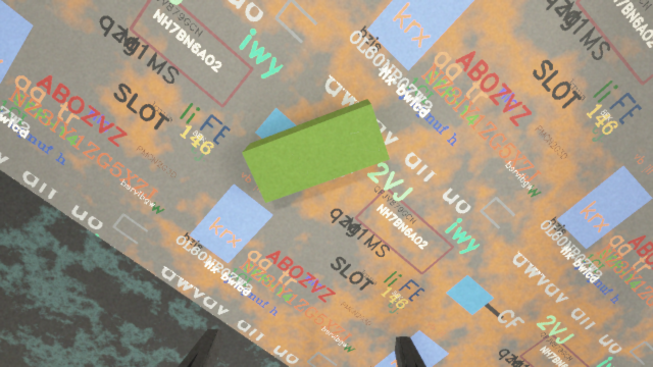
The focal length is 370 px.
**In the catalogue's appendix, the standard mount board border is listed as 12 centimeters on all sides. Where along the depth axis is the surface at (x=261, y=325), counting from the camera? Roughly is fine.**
35 centimeters

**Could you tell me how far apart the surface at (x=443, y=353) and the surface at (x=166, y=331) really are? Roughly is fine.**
106 centimeters

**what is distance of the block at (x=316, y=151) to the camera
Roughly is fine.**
26 centimeters

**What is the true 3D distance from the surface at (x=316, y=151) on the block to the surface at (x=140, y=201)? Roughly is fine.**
16 centimeters

